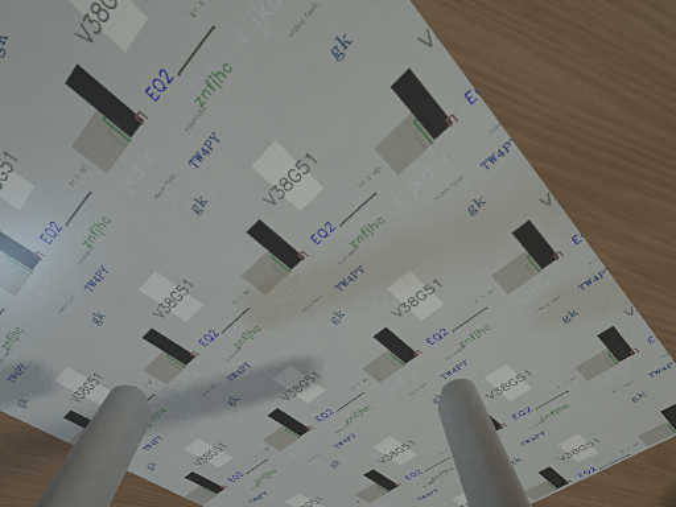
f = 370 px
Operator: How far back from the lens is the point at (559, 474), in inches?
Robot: 7.1 in
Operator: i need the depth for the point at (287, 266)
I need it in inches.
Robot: 4.8 in
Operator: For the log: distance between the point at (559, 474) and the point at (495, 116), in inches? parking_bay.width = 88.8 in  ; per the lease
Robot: 7 in
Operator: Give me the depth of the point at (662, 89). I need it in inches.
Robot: 3.9 in
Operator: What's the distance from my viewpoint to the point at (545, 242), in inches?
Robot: 4.7 in
